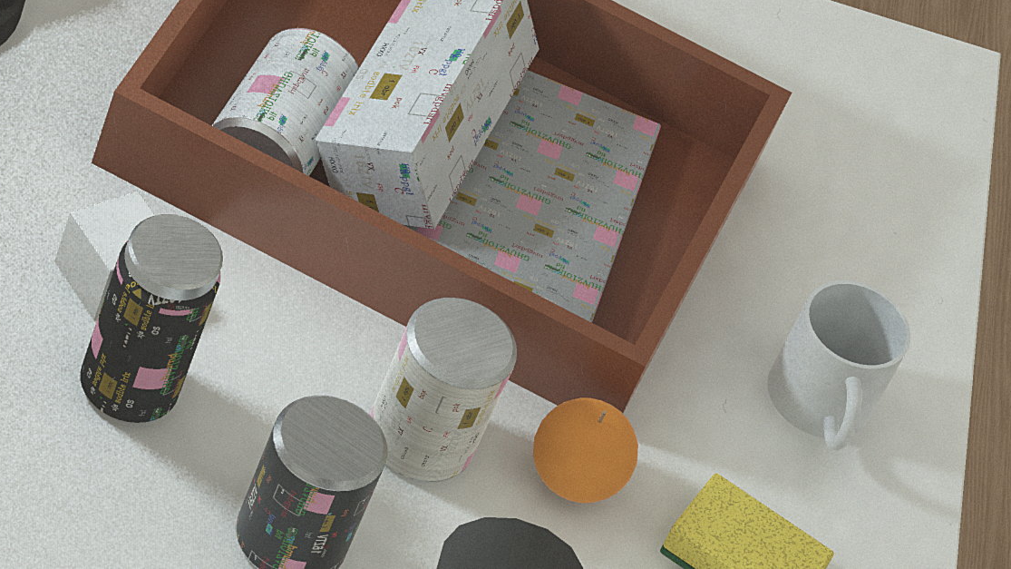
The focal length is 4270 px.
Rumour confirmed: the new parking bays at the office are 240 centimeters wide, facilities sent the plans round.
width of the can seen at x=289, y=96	6 centimeters
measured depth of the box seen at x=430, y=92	291 centimeters
